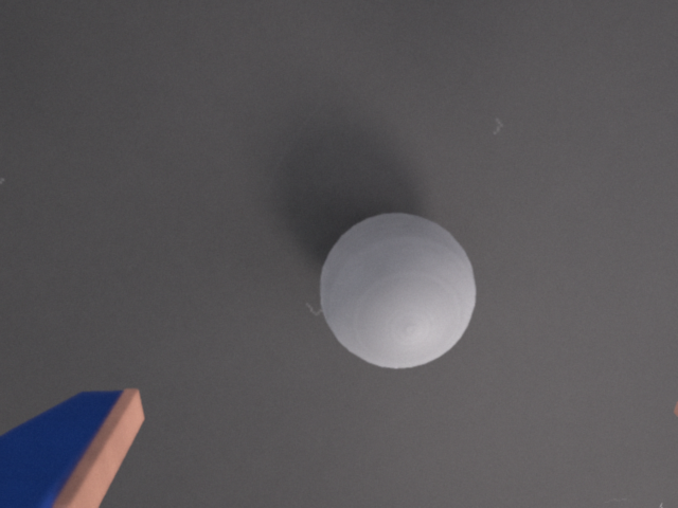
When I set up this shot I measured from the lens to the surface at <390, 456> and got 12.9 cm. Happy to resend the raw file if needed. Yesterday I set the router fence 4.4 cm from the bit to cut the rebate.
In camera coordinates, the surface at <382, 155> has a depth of 9.7 cm.
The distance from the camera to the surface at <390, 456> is 12.9 cm.
